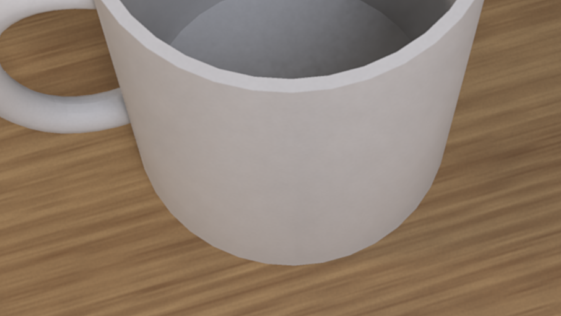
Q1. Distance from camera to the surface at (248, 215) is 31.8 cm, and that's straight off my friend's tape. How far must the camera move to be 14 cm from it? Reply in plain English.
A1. It works out to 17.8 cm.

